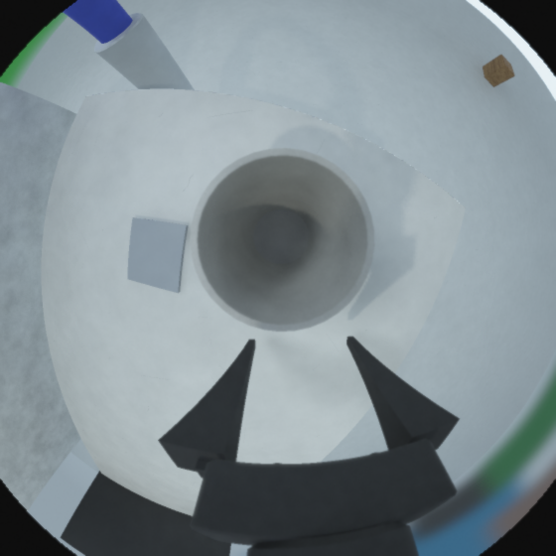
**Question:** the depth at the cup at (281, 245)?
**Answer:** 166mm

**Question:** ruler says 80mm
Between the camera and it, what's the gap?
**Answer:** 80mm

